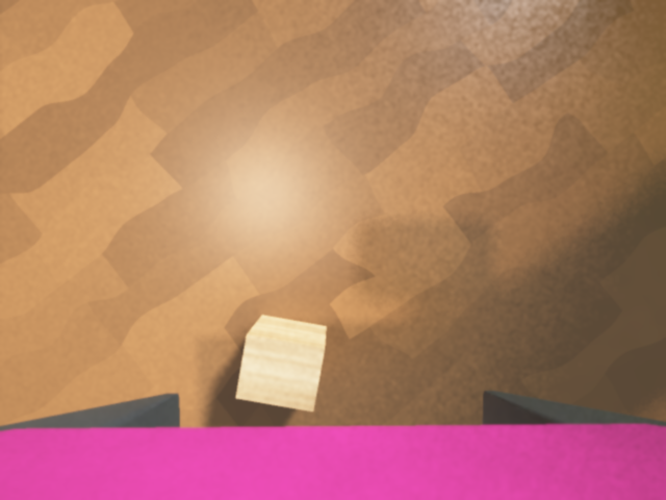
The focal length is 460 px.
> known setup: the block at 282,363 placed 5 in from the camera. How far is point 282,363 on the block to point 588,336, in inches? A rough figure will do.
4 in
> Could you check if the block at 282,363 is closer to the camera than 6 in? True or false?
true
